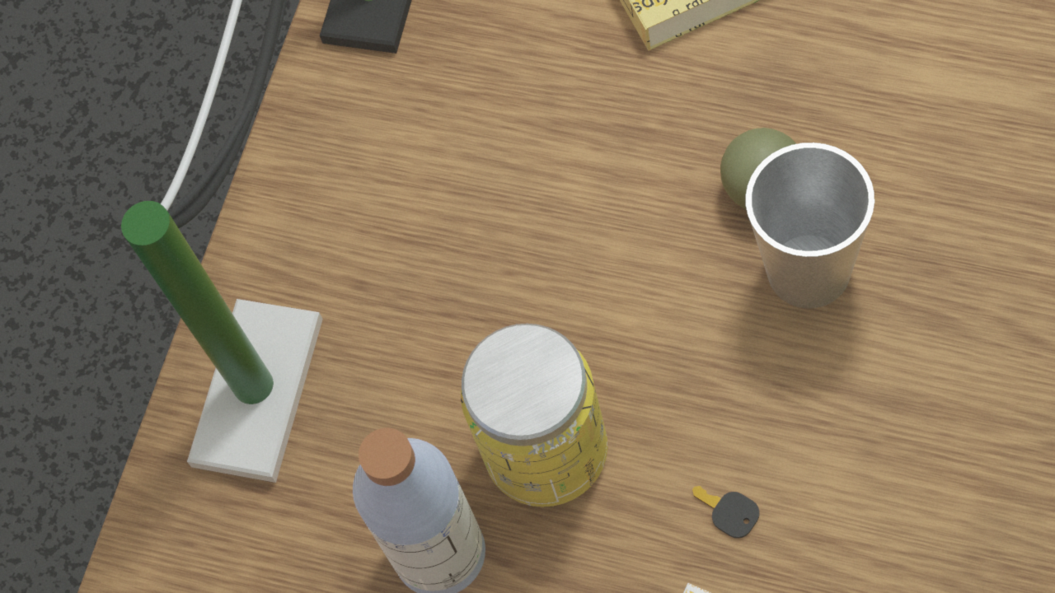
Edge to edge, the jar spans 78 mm.
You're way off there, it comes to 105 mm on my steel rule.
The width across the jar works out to 105 mm.
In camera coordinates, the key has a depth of 1706 mm.
